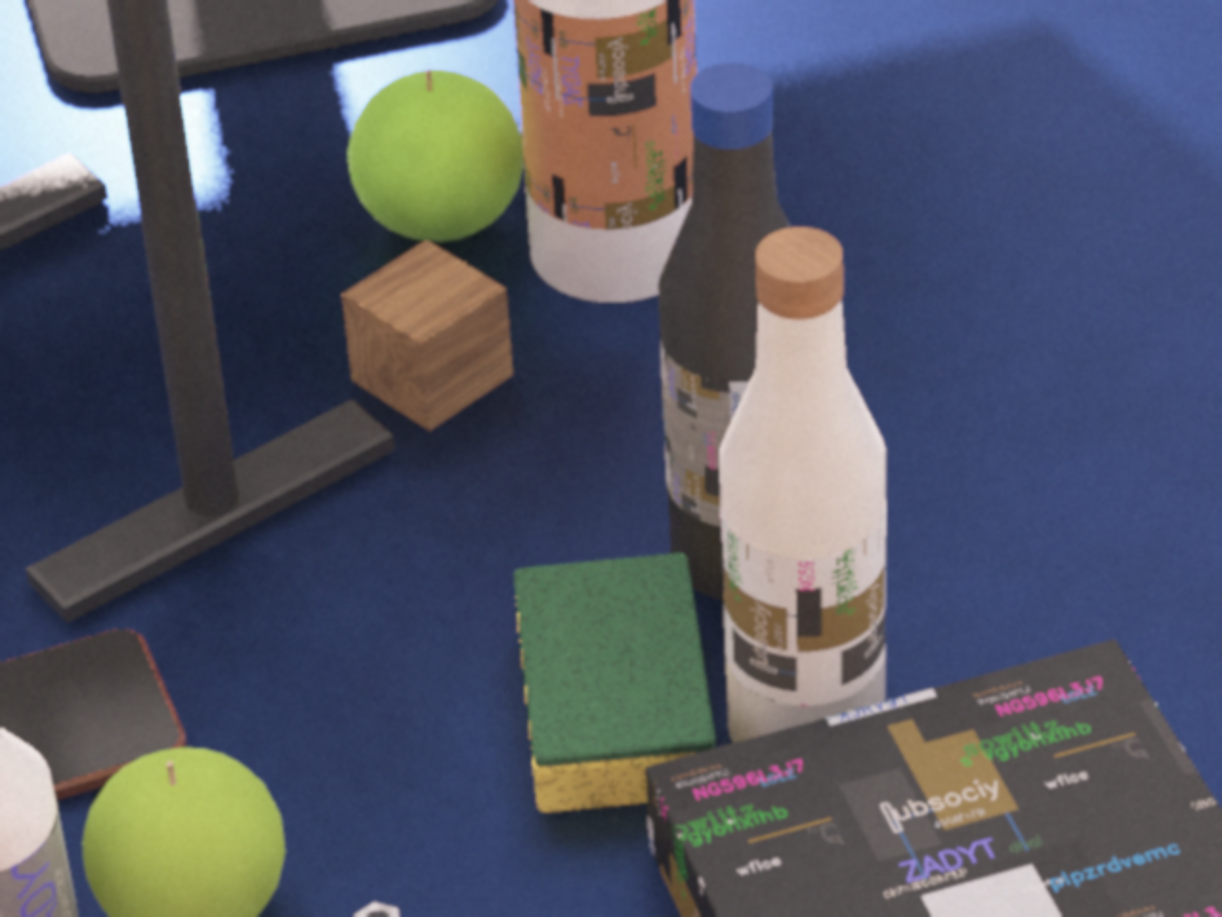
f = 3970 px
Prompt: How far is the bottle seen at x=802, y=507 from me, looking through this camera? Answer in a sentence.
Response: It's about 1.41 m away.

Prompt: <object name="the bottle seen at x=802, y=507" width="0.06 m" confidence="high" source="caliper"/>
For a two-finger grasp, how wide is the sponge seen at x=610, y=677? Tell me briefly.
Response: 0.07 m

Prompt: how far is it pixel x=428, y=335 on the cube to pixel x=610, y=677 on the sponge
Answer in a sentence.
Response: I get 0.2 m.

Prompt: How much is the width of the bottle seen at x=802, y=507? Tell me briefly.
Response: 0.06 m wide.

